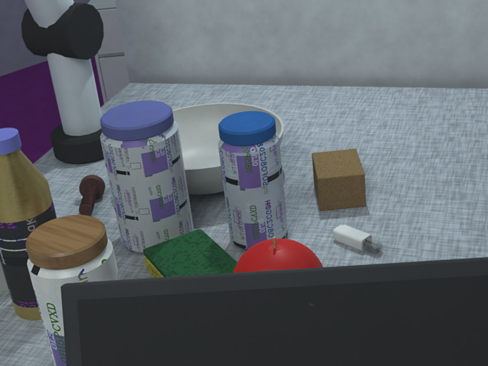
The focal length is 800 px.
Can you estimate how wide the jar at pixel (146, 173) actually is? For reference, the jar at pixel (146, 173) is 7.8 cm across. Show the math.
Physical size = 7.8 cm (given)
So the width is 7.8 cm.
